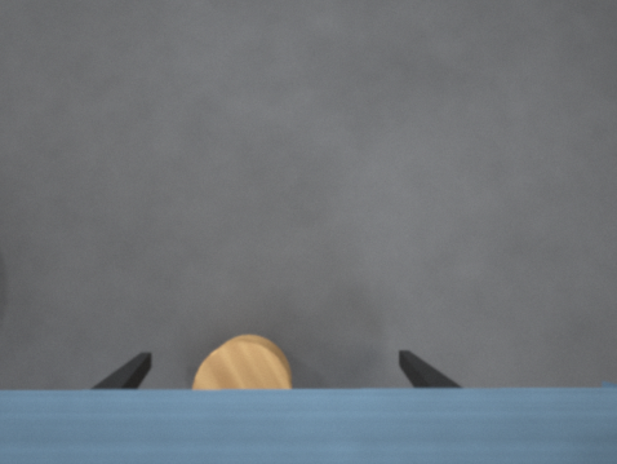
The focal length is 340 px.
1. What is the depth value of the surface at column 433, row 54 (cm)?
17.7 centimetres
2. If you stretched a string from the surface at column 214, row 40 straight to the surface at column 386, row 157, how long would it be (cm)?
10.9 centimetres
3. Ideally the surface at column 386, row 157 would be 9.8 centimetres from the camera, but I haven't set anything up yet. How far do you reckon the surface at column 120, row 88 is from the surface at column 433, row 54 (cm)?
16.1 centimetres
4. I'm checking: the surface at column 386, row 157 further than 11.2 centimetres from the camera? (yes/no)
yes
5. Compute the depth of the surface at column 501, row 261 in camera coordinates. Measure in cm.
16 centimetres
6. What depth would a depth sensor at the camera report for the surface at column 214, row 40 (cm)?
17.2 centimetres
